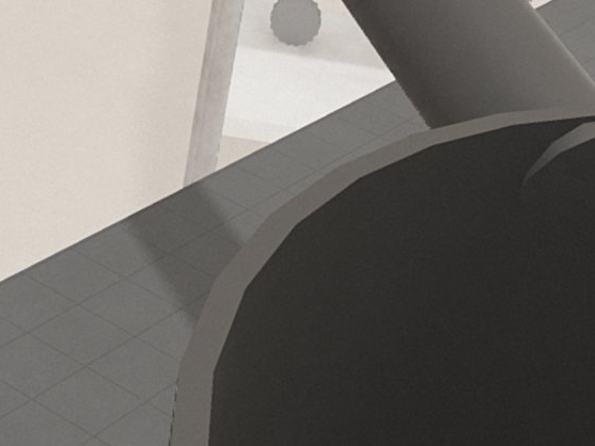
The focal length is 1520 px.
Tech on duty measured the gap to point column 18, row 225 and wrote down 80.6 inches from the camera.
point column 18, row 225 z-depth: 80.6 inches
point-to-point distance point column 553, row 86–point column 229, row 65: 42.3 inches
